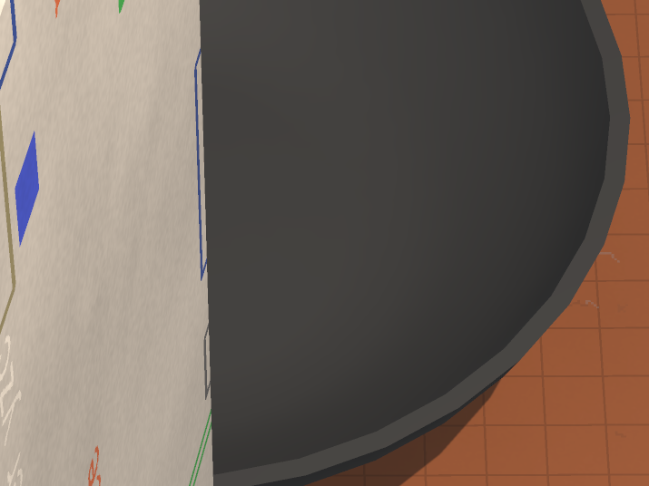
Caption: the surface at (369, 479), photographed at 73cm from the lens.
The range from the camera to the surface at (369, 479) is 73cm.
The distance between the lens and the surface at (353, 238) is 75.7cm.
